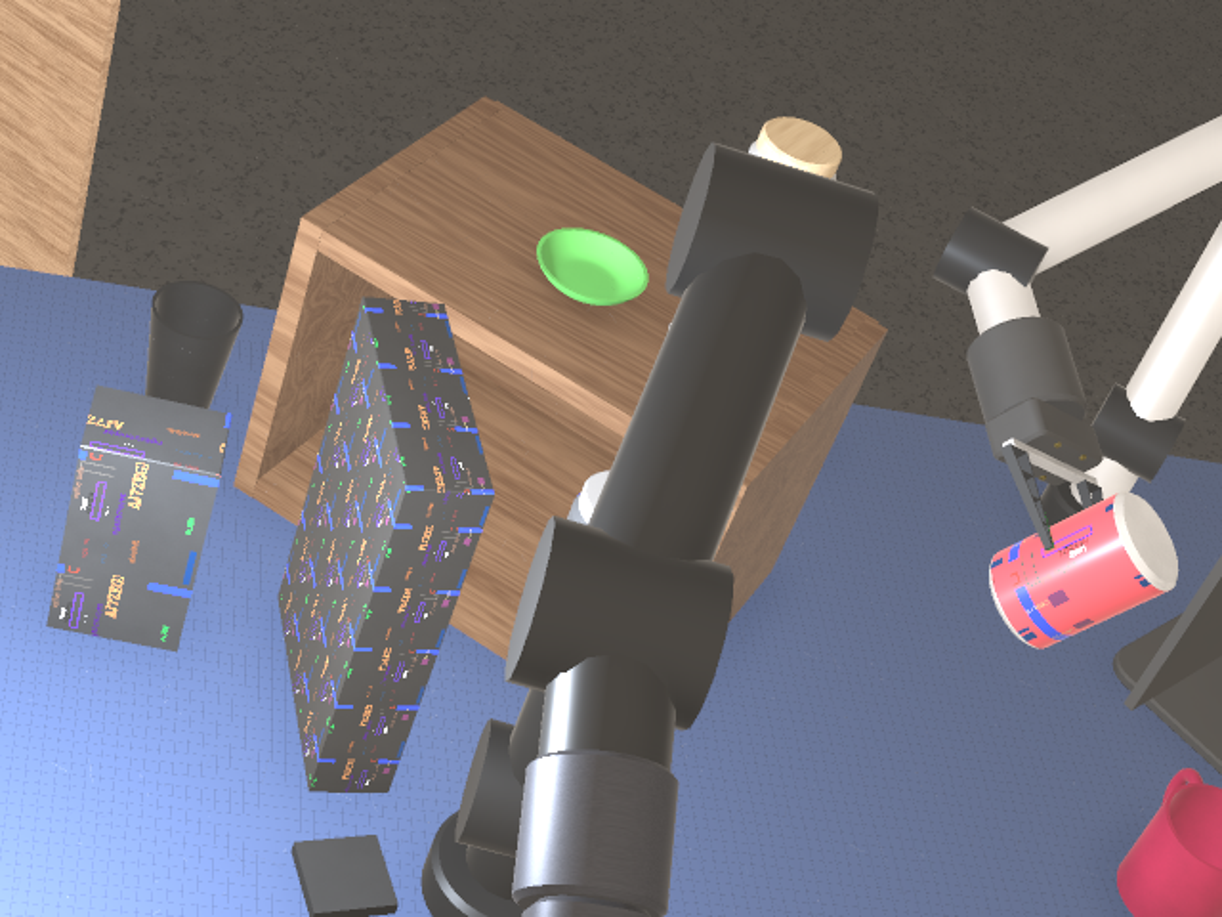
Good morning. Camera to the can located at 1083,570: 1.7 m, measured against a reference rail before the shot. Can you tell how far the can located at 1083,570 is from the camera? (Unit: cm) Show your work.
Depth = 170.0 cm, as given
No estimate is needed, so the answer is 170.0 cm.
